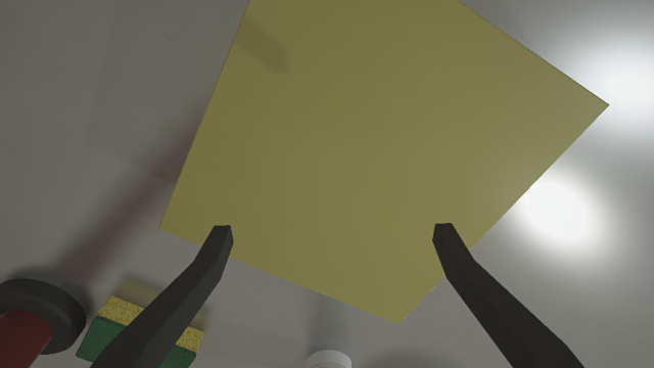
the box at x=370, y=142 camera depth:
0.22 meters
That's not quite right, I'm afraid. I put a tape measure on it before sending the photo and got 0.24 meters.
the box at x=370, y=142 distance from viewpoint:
0.24 meters
